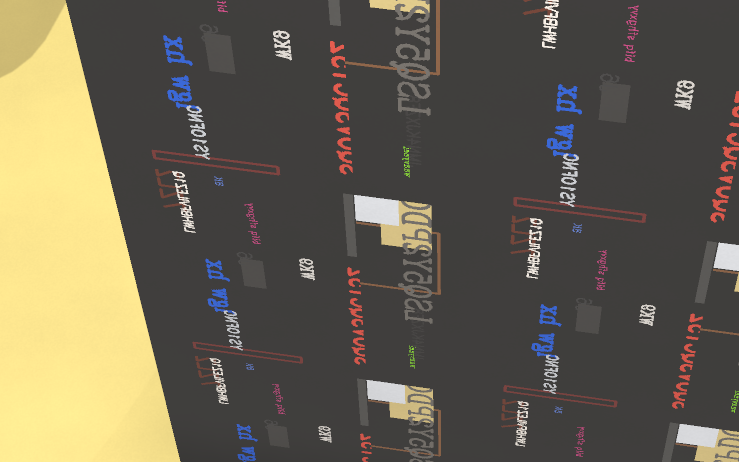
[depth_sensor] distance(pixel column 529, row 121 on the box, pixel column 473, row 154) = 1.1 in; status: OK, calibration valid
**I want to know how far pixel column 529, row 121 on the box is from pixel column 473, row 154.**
1.1 in

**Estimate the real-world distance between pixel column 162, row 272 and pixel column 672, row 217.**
8 in

